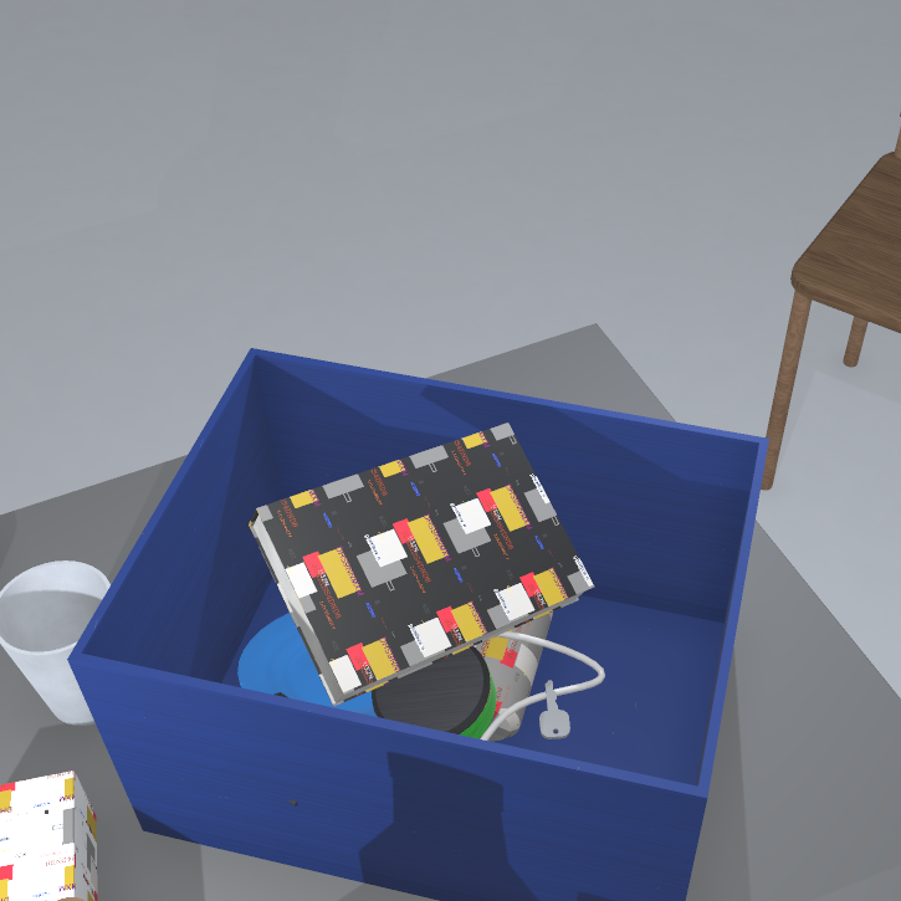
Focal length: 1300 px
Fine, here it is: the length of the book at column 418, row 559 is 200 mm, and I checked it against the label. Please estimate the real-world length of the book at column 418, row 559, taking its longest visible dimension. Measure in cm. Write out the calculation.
Actual size ≈ 20.0 cm (given)
No estimate is needed, so the answer is 20.0 cm.
